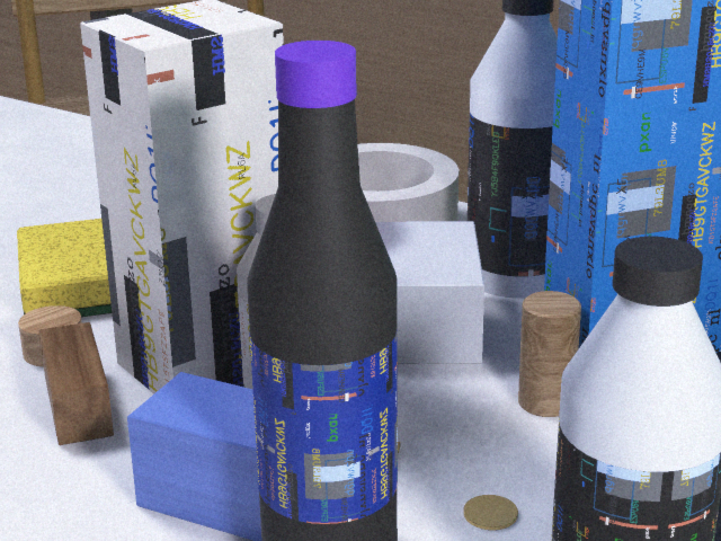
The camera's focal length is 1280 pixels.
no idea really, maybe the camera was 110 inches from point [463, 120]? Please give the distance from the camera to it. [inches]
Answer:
135.7 inches
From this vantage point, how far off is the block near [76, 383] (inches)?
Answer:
25.6 inches
